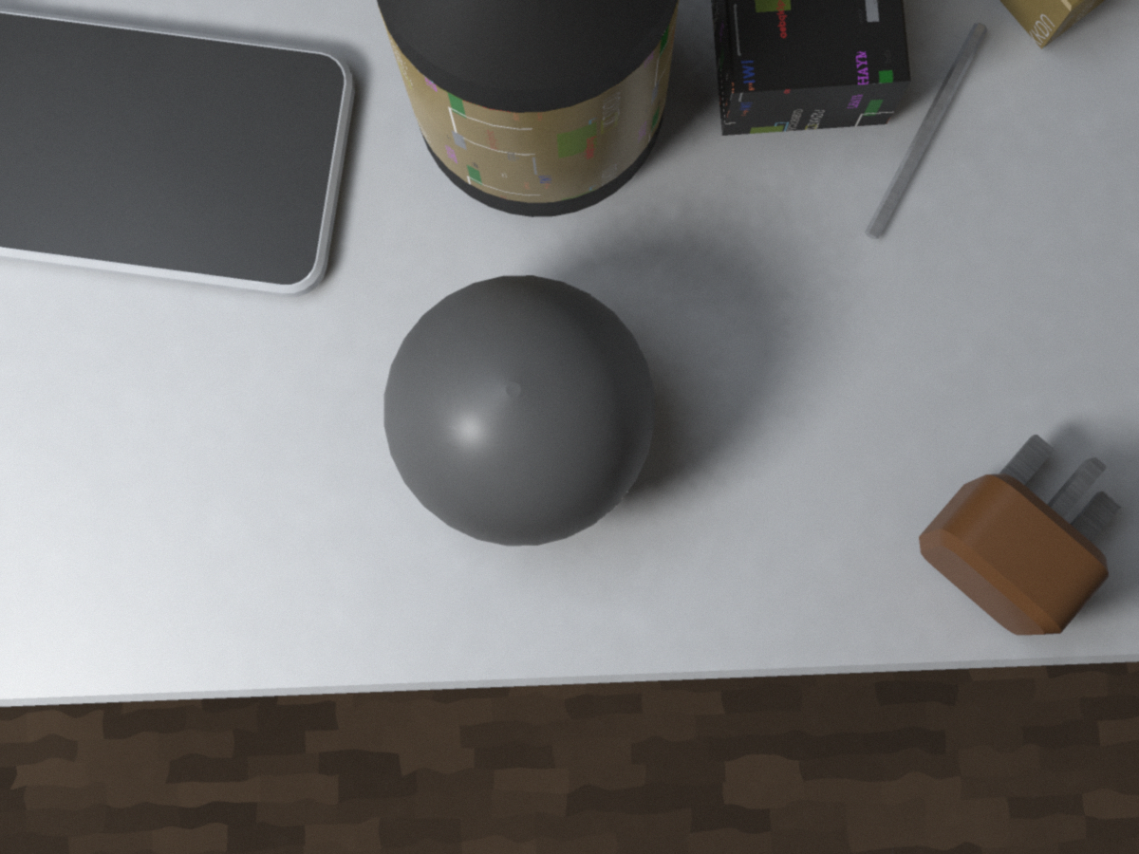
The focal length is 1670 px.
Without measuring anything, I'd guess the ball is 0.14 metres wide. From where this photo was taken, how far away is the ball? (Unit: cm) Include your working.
Physical size ≈ 6.4 cm
Opposite edges: (383, 410), (654, 410)
Size in the image = 654 - 383 = 271 px
Depth = focal length * physical size / size in the image = 1670 * 6.4 / 271 = 39.4 cm
